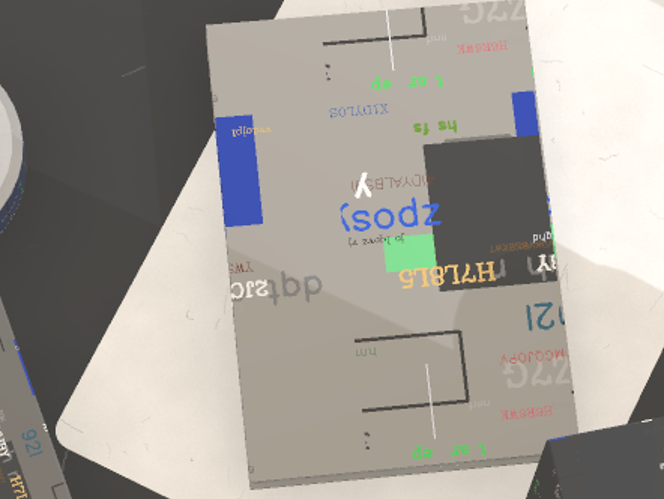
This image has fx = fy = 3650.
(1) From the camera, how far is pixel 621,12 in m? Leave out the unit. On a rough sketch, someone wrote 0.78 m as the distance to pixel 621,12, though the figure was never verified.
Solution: 1.51
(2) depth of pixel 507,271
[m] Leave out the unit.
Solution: 1.46
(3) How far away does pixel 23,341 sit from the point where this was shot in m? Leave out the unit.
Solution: 1.46
